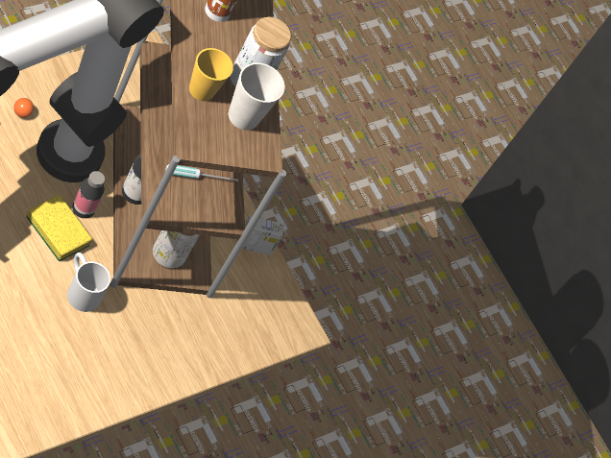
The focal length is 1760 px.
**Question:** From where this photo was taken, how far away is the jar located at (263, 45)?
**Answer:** It's 3.02 m away.

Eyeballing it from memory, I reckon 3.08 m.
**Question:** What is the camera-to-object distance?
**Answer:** 3.02 m or so.

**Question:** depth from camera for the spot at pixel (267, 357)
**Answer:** I'd say 3.42 m.

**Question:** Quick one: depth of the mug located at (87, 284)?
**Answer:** It's 3.37 m away.

